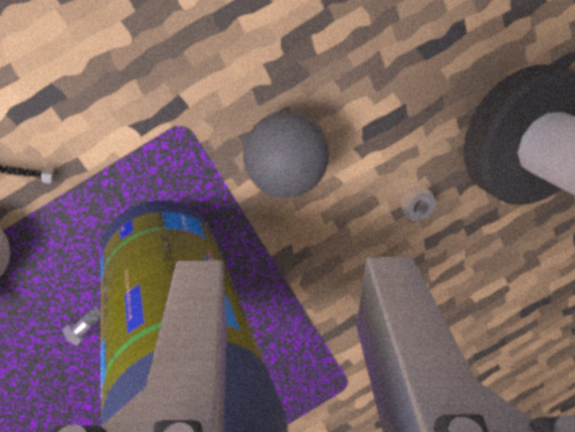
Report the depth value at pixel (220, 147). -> 28.4 cm
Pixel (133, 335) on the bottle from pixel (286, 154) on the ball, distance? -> 11.3 cm
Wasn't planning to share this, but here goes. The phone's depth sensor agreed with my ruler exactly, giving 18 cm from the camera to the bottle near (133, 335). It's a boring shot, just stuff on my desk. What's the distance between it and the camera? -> 18 cm
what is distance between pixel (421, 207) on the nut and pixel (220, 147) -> 13.5 cm
